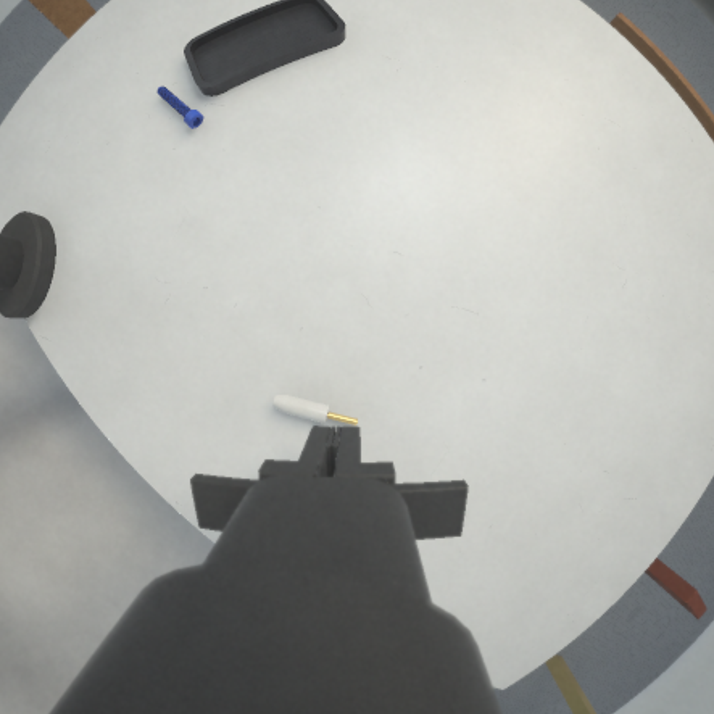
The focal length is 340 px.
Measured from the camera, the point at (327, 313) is 196 millimetres away.
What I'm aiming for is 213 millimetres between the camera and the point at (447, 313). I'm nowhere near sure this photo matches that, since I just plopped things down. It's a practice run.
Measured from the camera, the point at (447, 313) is 196 millimetres away.
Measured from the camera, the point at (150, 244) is 192 millimetres away.
